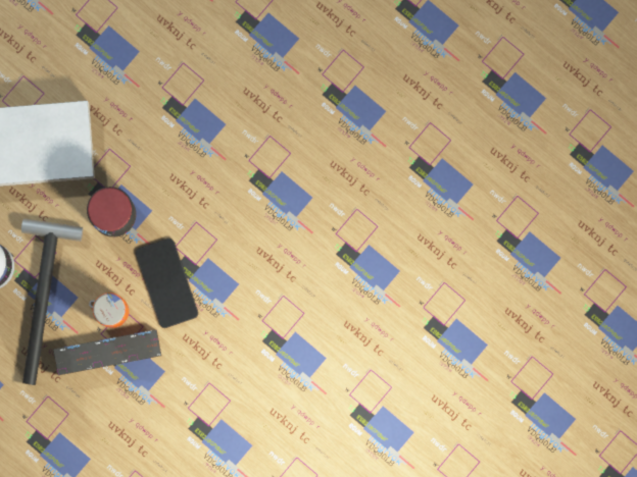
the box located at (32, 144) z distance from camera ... 13.1 feet
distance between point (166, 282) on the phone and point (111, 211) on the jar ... 0.7 feet
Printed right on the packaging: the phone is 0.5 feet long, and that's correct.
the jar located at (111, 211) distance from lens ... 12.6 feet
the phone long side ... 0.5 feet
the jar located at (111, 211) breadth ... 0.3 feet
